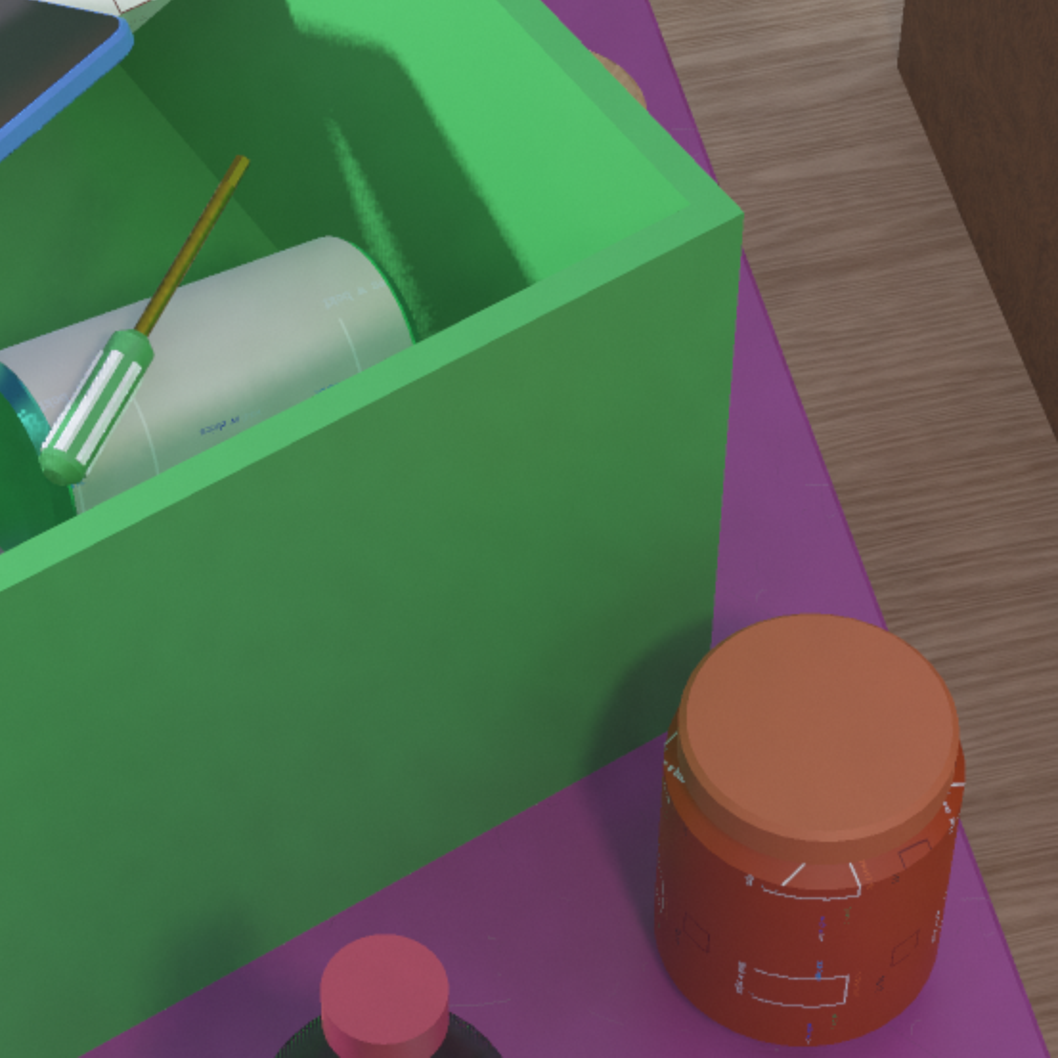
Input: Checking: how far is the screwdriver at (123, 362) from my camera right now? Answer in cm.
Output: 114.3
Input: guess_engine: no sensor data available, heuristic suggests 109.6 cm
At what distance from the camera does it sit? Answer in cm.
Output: 114.3
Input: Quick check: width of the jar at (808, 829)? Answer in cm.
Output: 7.9
